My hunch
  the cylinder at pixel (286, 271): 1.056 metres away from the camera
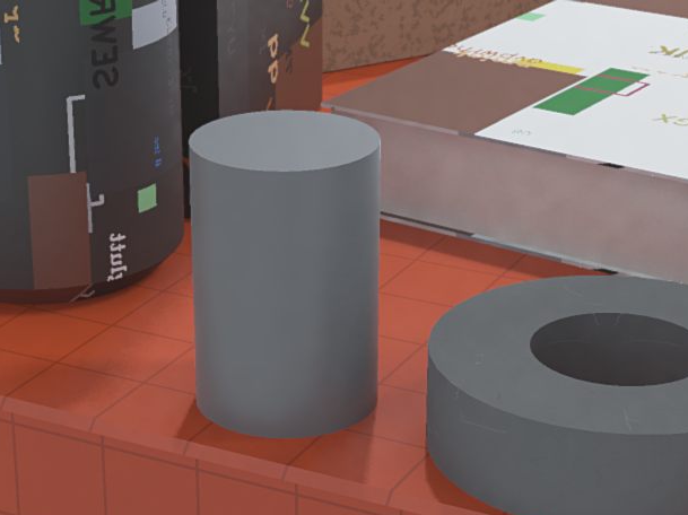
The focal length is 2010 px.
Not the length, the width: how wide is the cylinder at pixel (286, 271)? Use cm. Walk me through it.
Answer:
Distance from the camera ≈ 37.1 cm
Endpoints: (192, 274), (379, 274)
Apparent span = 379 − 192 = 187 px
Physical span = distance from the camera × apparent span / focal length = 37.1 × 187 / 2010 = 3.5 cm
